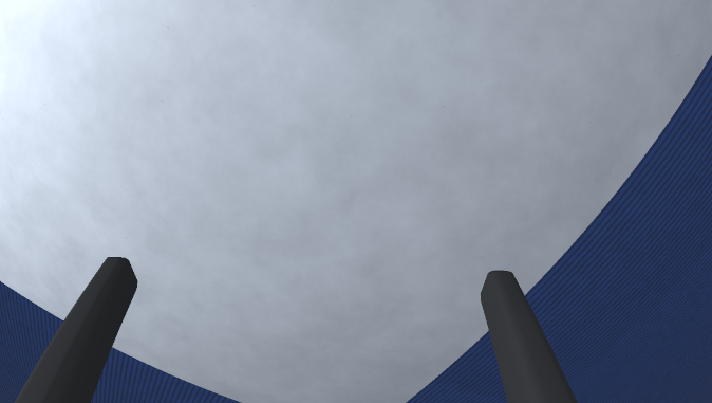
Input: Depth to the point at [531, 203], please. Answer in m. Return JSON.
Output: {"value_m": 0.385}
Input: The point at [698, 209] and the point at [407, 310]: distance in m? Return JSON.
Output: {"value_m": 1.394}
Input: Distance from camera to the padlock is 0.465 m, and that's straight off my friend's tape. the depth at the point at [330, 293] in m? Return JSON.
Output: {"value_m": 0.448}
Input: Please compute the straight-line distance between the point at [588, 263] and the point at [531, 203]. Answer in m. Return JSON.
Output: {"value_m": 1.115}
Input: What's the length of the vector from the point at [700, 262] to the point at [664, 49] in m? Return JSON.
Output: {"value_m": 1.573}
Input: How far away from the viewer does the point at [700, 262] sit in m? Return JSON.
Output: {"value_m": 1.294}
